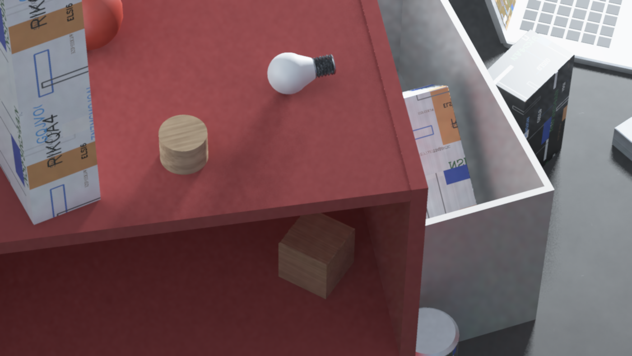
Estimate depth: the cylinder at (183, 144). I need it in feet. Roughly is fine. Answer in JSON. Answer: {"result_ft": 6}
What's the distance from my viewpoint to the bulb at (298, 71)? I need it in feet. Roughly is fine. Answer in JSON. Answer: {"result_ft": 6}
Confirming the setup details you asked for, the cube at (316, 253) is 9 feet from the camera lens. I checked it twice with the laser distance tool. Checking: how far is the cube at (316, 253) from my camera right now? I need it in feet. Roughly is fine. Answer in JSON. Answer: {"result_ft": 9}
